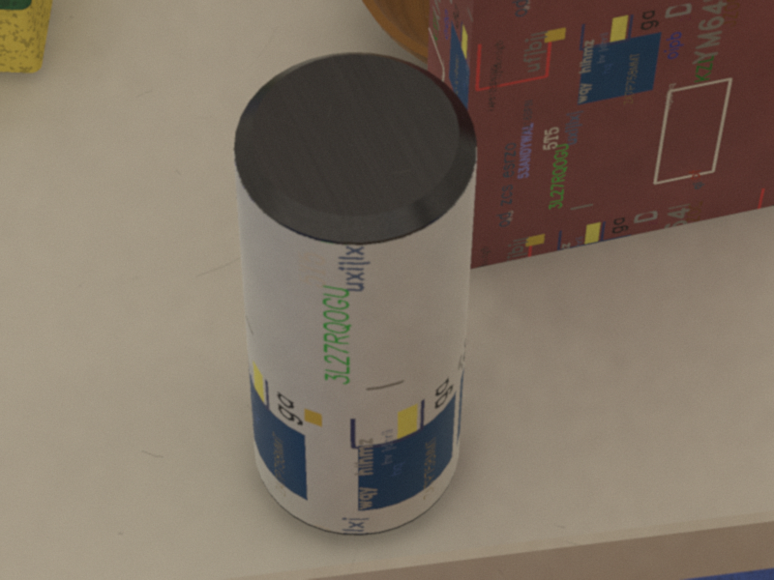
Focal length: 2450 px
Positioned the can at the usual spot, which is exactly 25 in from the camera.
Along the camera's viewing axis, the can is 25 in out.
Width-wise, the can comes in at 2.4 in.
